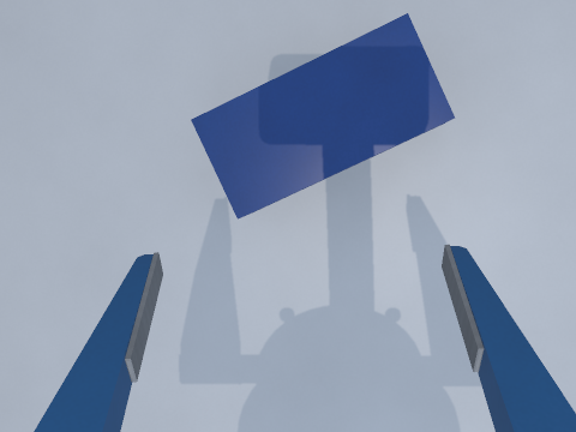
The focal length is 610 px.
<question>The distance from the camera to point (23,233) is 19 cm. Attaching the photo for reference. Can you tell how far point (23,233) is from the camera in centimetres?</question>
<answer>19 cm</answer>
